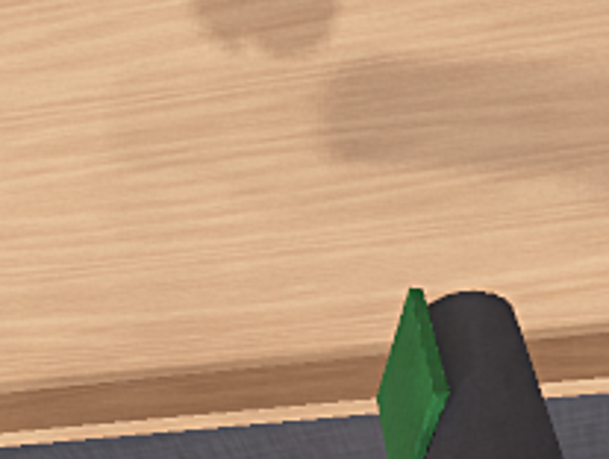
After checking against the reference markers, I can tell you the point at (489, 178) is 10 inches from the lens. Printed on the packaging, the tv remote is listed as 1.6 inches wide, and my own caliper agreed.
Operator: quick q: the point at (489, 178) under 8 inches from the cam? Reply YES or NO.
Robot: NO.
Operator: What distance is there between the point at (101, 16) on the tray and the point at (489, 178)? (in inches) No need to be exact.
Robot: 4
